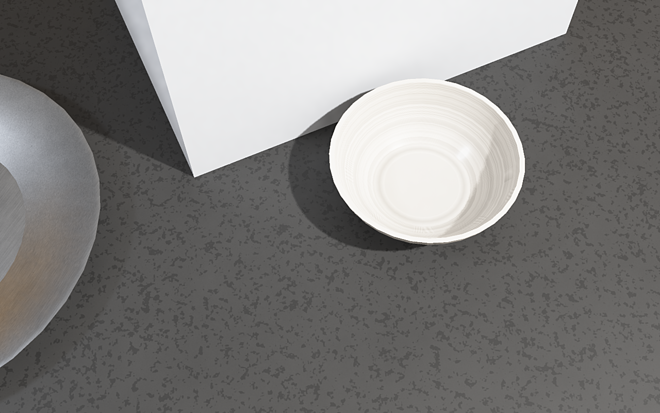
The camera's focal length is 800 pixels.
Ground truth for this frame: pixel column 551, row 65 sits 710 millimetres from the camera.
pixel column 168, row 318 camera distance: 596 millimetres
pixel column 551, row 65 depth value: 710 millimetres
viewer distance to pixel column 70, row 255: 599 millimetres
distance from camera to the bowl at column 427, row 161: 656 millimetres
